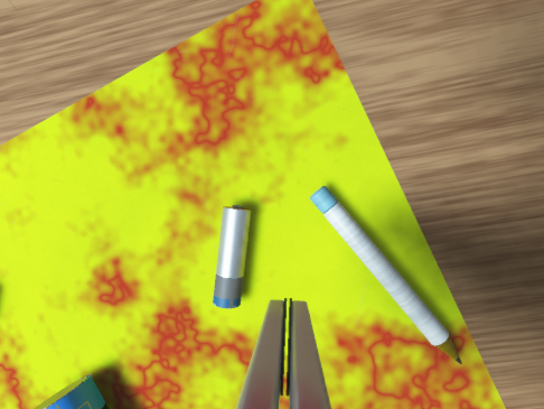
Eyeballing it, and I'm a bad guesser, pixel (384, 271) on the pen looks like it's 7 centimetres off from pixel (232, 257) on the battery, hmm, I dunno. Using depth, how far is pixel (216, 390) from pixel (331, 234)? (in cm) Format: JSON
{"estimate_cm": 10.7}

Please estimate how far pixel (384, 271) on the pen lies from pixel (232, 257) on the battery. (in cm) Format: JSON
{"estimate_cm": 7.4}

